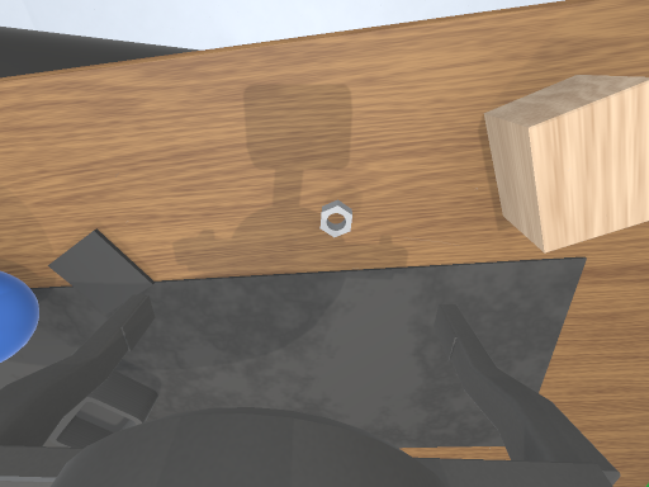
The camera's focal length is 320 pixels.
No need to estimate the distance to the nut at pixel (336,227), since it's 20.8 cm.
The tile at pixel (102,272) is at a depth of 23.1 cm.
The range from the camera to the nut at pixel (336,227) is 20.8 cm.
